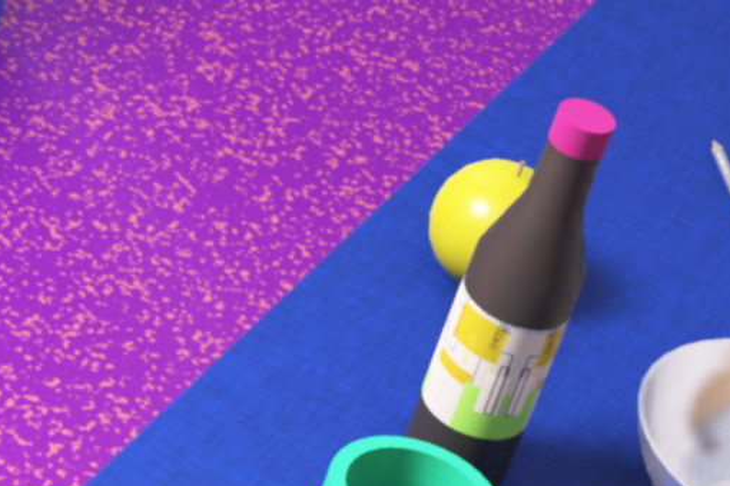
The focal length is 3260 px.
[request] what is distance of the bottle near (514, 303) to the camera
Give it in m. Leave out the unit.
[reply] 1.69
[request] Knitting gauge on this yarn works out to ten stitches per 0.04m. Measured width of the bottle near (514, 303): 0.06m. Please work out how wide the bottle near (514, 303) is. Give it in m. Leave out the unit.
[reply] 0.06
